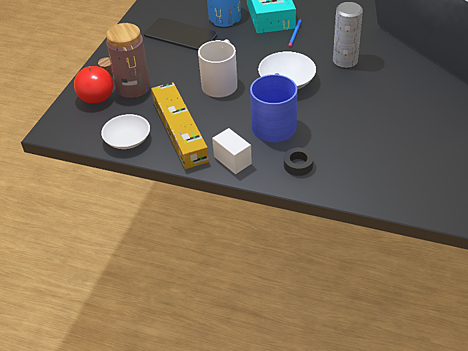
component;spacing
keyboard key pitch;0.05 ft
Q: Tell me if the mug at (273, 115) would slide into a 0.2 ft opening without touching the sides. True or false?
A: False
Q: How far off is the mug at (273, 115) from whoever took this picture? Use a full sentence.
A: The depth of the mug at (273, 115) is 4 ft.
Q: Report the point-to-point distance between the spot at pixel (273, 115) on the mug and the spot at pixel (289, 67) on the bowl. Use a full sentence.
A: In the real scene, the spot at pixel (273, 115) on the mug and the spot at pixel (289, 67) on the bowl are separated by 0.8 ft, point to point.
